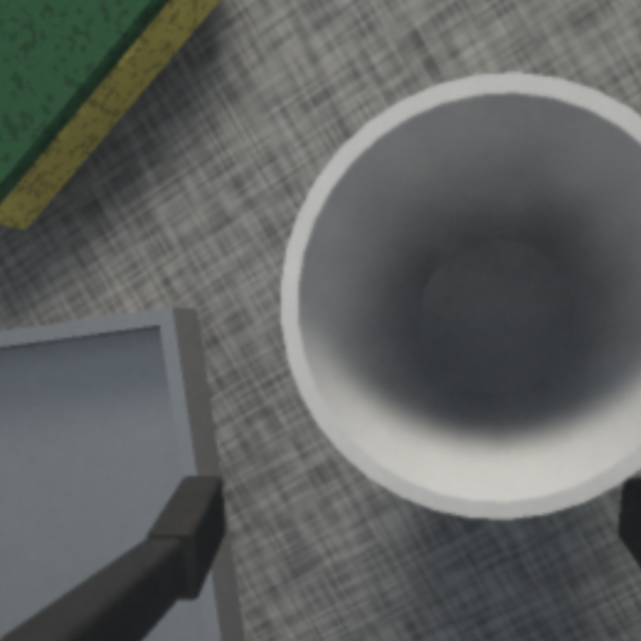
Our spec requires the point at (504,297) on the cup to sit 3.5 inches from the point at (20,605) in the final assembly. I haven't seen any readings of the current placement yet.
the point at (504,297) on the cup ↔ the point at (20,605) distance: 7.4 inches
